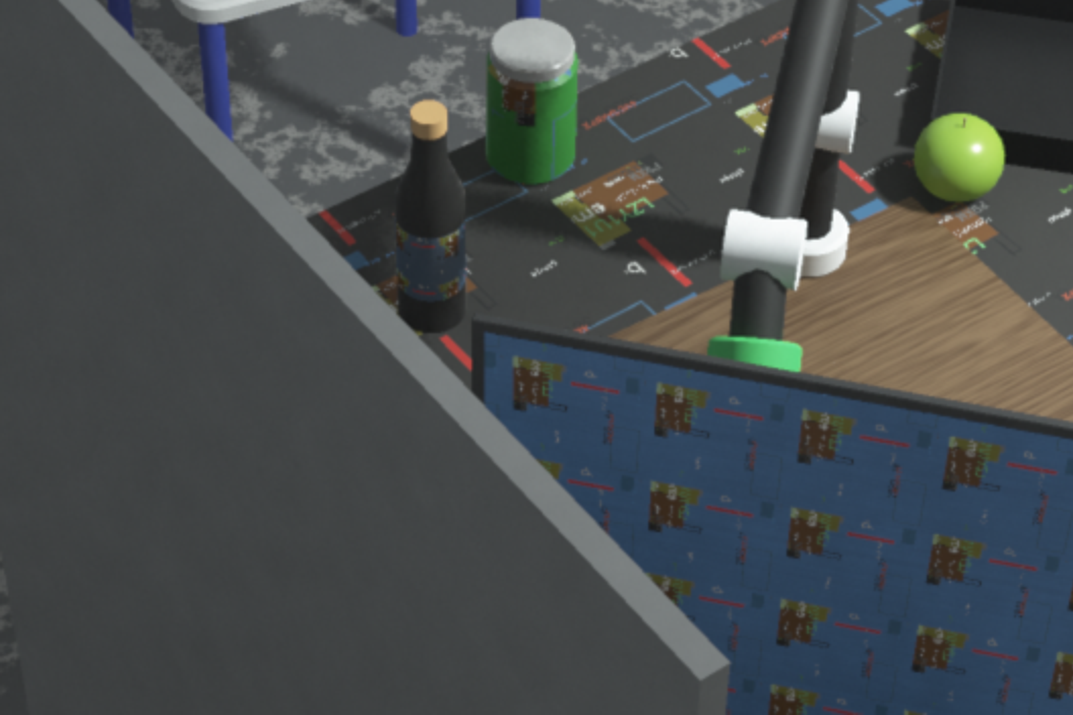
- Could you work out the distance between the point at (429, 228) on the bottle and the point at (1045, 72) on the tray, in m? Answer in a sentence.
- I'd say 0.7 meters.
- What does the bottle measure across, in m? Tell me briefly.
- 0.06 meters or so.
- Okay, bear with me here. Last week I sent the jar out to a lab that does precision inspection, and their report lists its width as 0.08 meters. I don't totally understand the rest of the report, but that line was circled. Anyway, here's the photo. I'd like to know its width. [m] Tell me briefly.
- 0.08 meters
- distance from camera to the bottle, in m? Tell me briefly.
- 2.39 meters from the camera.
